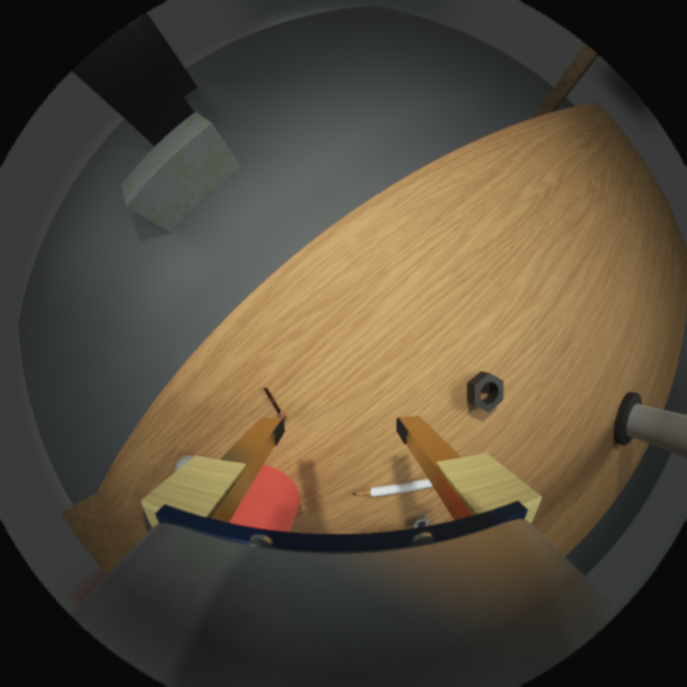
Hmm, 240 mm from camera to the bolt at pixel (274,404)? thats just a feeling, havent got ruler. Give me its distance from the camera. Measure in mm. 208 mm
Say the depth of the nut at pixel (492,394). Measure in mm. 194 mm
